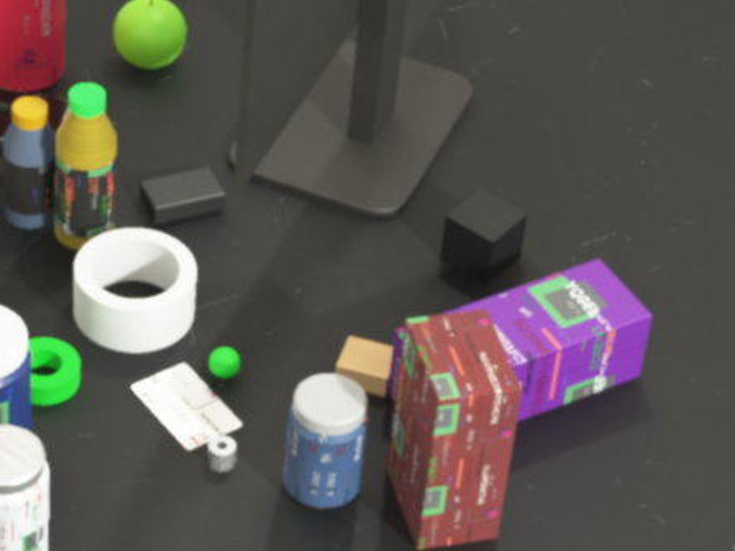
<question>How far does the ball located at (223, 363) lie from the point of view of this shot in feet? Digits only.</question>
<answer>7.6</answer>
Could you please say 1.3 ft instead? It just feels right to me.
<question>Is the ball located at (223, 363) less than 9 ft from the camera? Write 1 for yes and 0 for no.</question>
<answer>1</answer>
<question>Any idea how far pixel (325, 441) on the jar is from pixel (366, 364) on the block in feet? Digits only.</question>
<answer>0.5</answer>
